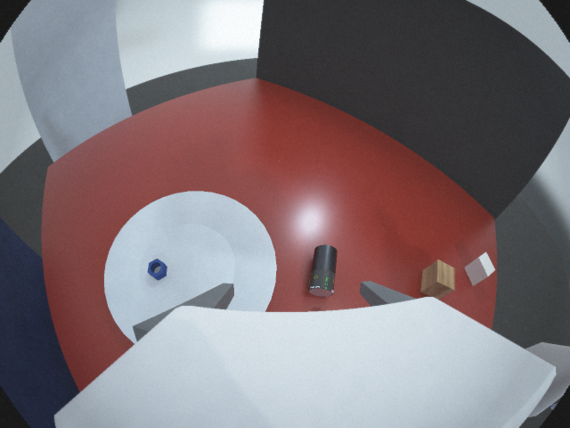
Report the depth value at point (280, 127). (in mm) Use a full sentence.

Seen from the camera, point (280, 127) lies at a depth of 418 mm.

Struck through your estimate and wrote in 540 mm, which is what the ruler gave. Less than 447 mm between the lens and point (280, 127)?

no

